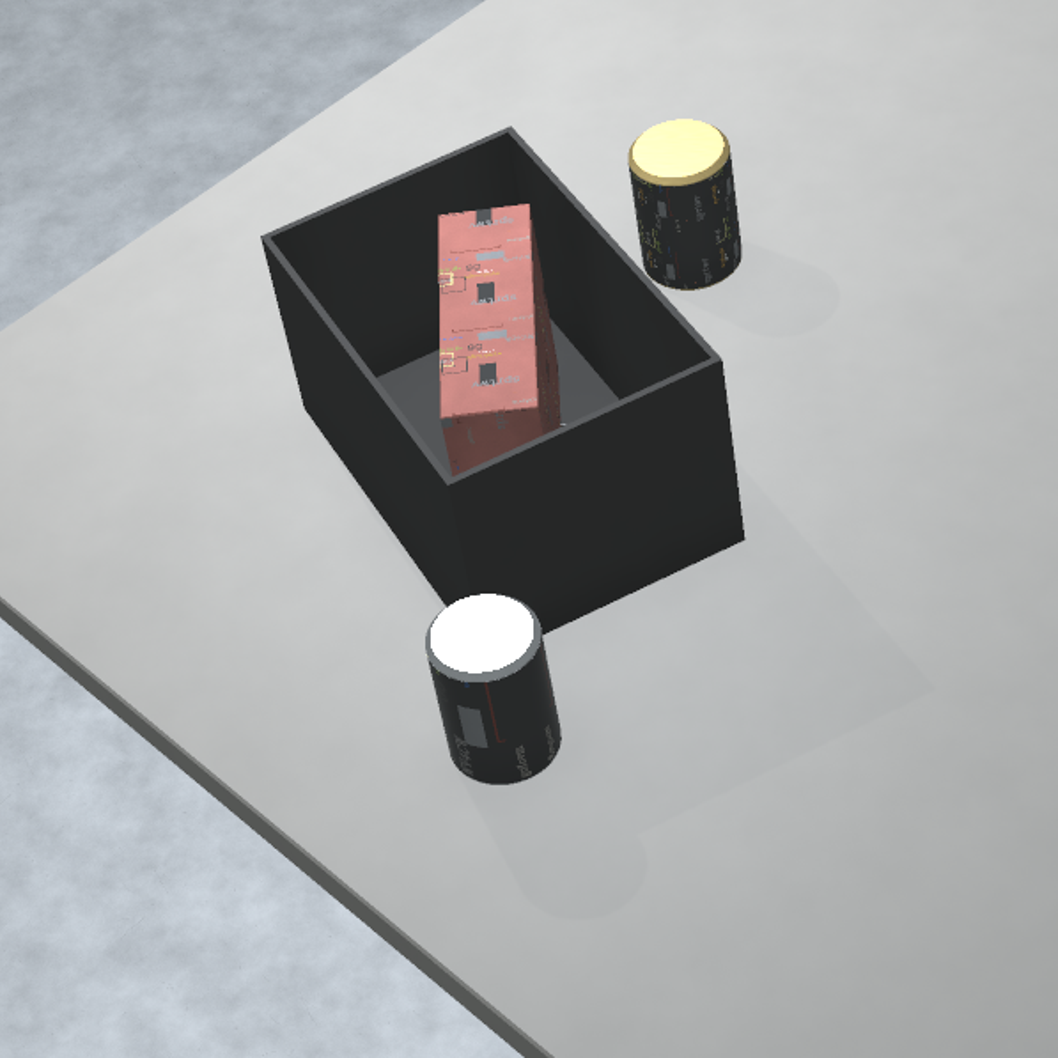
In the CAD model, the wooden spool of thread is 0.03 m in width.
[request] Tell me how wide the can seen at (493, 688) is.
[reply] 0.07 m.
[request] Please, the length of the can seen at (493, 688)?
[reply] 0.13 m.
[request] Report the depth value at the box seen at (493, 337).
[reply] 2.08 m.
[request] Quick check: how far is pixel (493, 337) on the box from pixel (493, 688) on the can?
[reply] 0.26 m.
